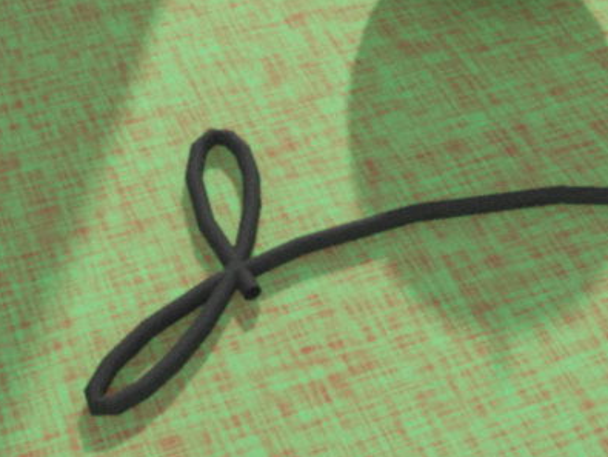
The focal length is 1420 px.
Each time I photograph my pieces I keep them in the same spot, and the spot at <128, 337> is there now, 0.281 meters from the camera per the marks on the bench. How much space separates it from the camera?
0.281 meters
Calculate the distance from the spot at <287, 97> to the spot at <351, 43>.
0.026 meters
